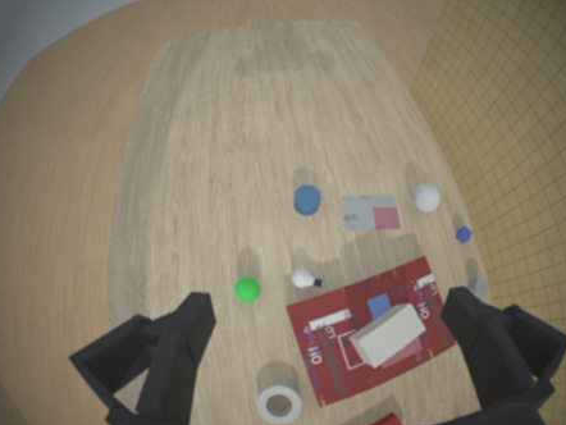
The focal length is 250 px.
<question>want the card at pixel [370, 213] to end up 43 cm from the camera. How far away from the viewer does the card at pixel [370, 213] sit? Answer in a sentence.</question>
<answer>The depth of the card at pixel [370, 213] is 36 cm.</answer>
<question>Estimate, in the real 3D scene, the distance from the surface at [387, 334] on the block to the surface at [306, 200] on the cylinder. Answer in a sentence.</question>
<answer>The distance from the surface at [387, 334] on the block to the surface at [306, 200] on the cylinder is 20 cm.</answer>
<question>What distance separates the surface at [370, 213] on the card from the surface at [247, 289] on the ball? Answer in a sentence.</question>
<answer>The vector from the surface at [370, 213] on the card to the surface at [247, 289] on the ball has a length of 20 cm.</answer>
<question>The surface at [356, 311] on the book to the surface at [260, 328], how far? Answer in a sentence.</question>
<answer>In the real scene, the surface at [356, 311] on the book and the surface at [260, 328] are separated by 12 cm, point to point.</answer>
